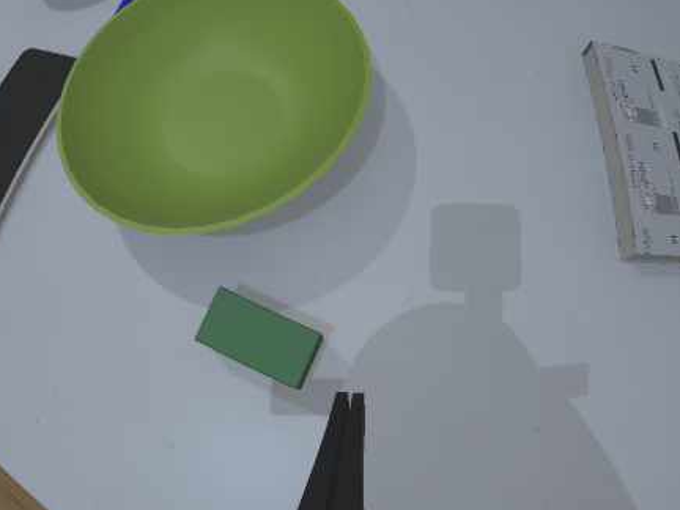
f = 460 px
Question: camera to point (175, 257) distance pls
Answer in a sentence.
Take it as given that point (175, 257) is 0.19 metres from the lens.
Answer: The stated value is 0.19 metres.

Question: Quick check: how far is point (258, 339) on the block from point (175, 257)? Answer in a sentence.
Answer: I get 0.06 metres.

